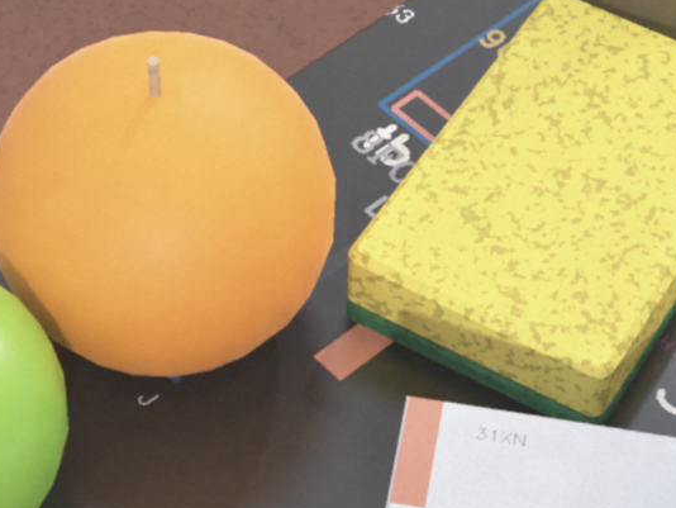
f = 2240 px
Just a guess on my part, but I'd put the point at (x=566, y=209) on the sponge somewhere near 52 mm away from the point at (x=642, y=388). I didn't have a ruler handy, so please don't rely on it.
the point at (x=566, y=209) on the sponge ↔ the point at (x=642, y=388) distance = 45 mm
